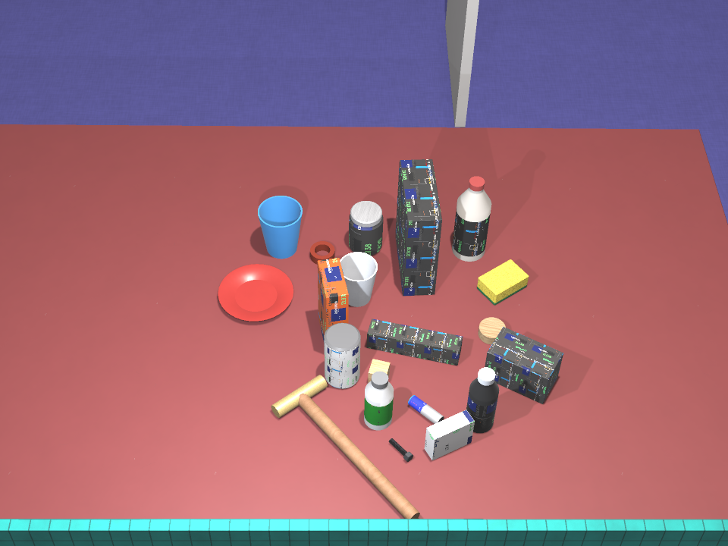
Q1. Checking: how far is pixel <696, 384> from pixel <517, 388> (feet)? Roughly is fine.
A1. ~1 ft

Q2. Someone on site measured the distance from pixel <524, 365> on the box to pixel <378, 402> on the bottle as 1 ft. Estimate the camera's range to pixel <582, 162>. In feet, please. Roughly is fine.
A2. ~9 ft

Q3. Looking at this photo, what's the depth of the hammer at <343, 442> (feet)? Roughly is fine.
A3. ~7 ft

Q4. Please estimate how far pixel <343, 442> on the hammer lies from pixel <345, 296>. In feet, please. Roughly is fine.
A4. ~1 ft

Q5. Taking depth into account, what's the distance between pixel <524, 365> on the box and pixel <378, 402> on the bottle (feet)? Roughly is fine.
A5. 1 ft

